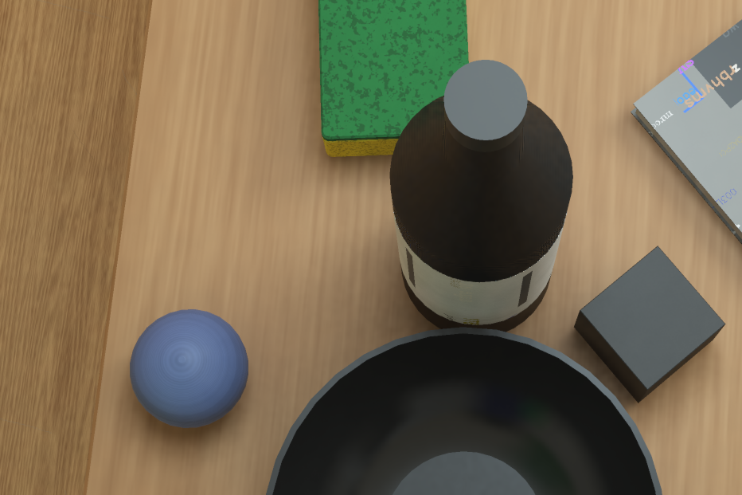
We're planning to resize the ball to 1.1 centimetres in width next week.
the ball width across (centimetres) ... 5.5
